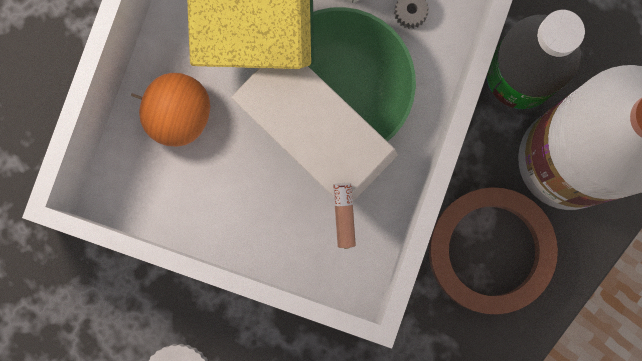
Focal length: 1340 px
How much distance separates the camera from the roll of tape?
Approximately 112.4 cm
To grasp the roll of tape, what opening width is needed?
Approximately 10.7 cm
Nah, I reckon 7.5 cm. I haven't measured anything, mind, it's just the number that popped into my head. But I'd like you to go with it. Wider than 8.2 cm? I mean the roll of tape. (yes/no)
Yes
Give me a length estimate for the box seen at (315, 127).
Approximately 12.9 cm
